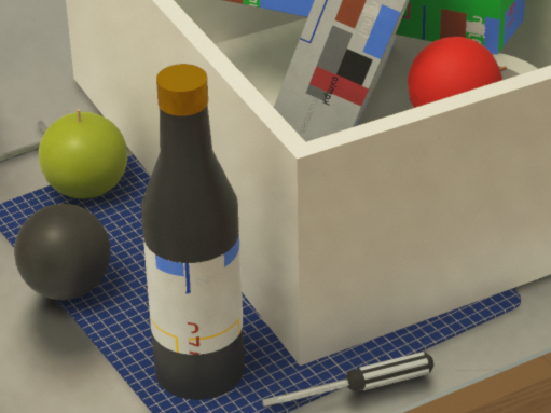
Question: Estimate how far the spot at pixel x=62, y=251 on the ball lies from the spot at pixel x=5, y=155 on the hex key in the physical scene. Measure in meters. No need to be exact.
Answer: 0.2

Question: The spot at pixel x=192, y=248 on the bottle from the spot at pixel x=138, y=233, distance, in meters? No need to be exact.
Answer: 0.22

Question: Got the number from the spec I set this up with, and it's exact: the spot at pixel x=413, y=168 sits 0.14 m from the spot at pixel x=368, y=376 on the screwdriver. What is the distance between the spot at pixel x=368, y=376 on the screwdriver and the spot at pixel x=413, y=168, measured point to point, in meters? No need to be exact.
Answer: 0.14

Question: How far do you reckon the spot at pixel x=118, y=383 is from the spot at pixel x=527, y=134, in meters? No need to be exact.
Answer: 0.32

